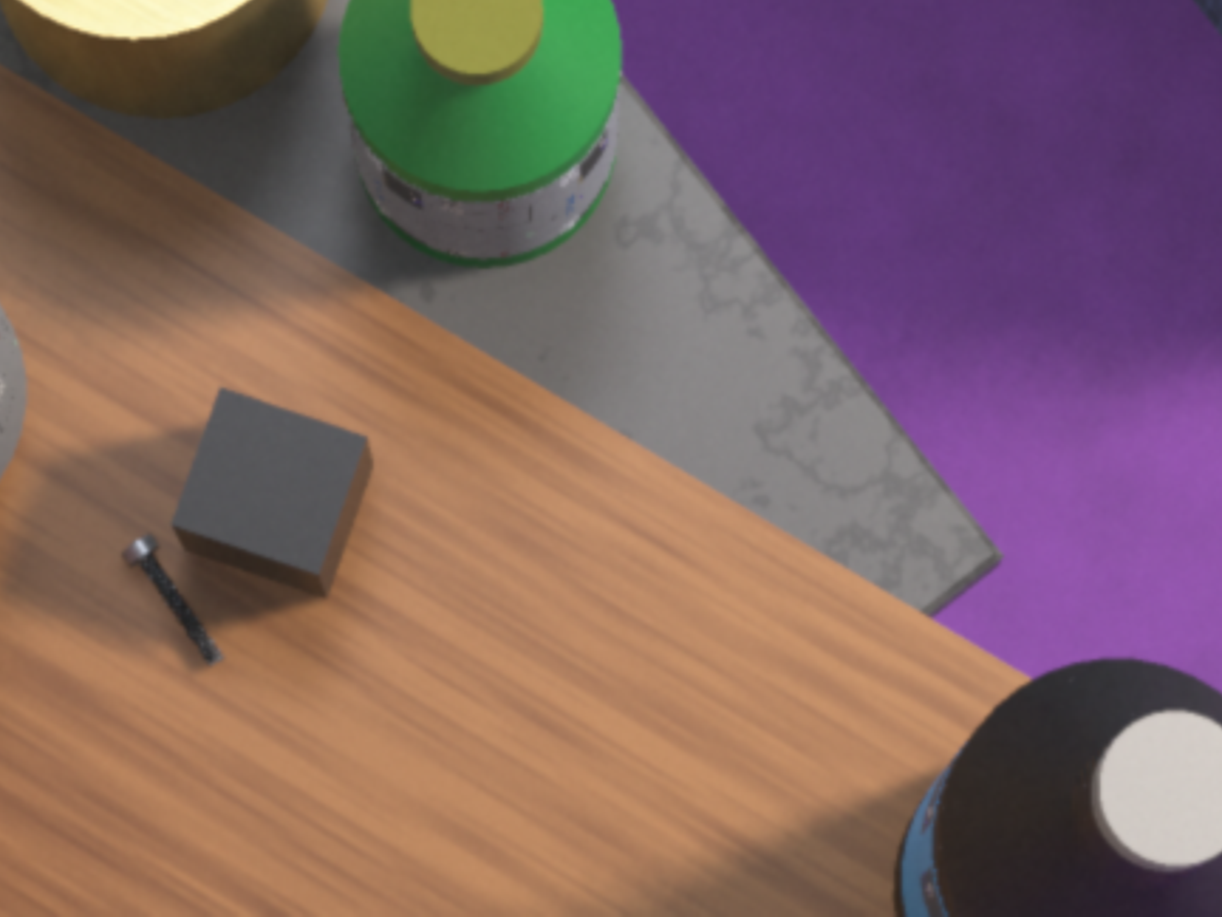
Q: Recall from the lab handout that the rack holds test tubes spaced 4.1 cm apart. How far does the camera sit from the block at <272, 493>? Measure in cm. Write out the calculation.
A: Physical span ≈ 4.0 cm
Endpoints: (194, 465), (352, 520)
Span in pixels = √((352 − 194)² + (520 − 465)²) = 167 px
Focal length ≈ 5640 px
Distance = focal length × physical span ÷ span in pixels = 5640 × 4.0 ÷ 167 = 135.1 cm
